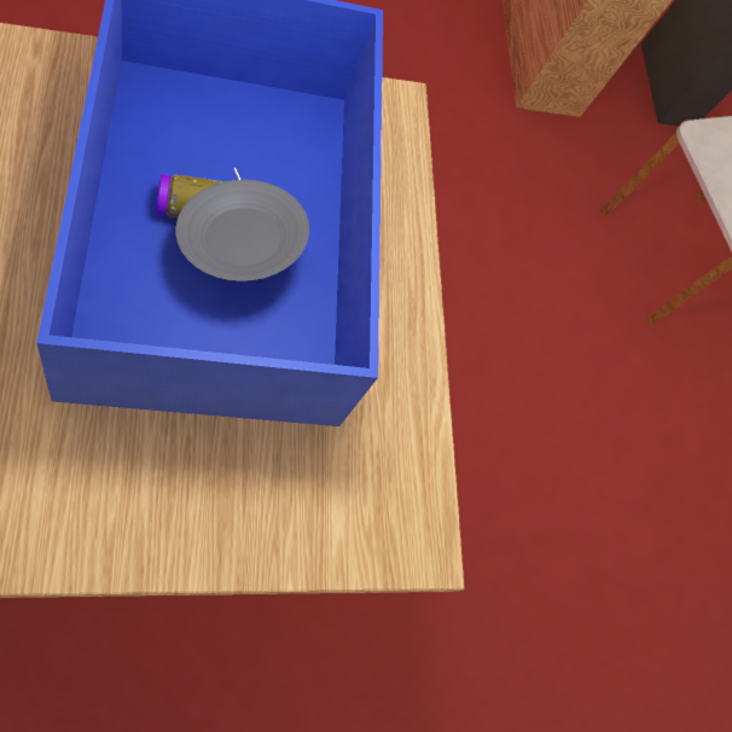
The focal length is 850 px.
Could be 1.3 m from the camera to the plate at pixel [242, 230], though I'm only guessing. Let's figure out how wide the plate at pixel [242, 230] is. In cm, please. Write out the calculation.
Depth ≈ 123.6 cm
Endpoints: (176, 230), (308, 230)
Size in pixels = 308 − 176 = 132 px
Actual size = depth × size in pixels ÷ focal length = 123.6 × 132 ÷ 850 = 19.2 cm
